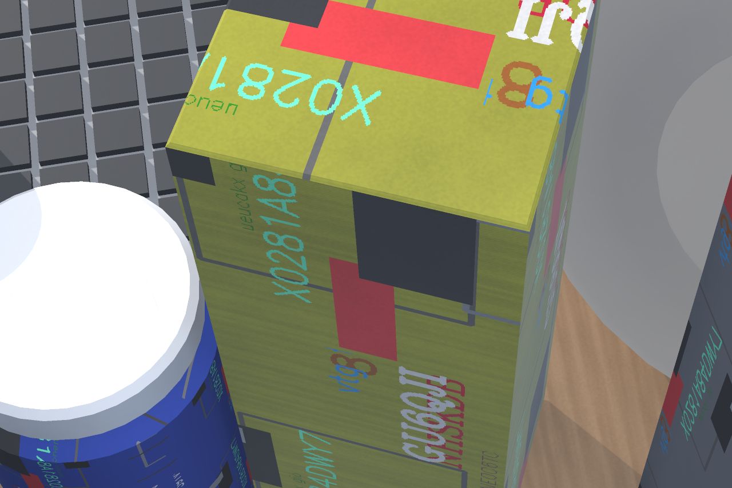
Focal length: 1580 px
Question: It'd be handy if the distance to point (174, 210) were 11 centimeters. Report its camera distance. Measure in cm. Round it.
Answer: ~51 centimeters.

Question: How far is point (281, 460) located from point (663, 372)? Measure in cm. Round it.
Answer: ~12 centimeters.

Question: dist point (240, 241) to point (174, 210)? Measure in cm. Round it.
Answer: ~20 centimeters.

